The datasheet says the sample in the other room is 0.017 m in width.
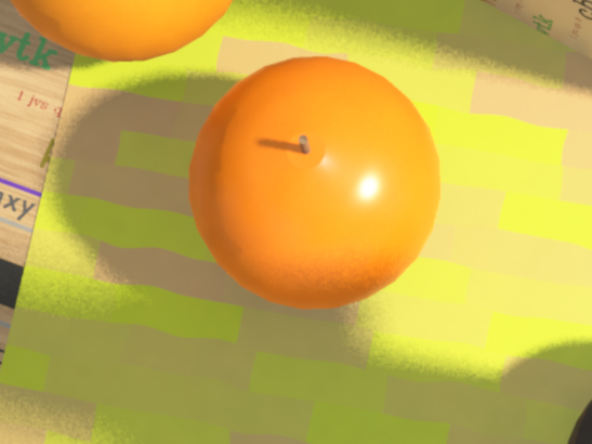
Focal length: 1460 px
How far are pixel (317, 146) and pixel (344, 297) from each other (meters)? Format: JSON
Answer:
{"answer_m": 0.047}
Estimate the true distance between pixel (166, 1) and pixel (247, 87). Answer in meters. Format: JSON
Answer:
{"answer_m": 0.037}
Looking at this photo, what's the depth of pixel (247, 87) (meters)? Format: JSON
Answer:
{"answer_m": 0.417}
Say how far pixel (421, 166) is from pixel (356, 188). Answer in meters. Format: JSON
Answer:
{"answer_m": 0.024}
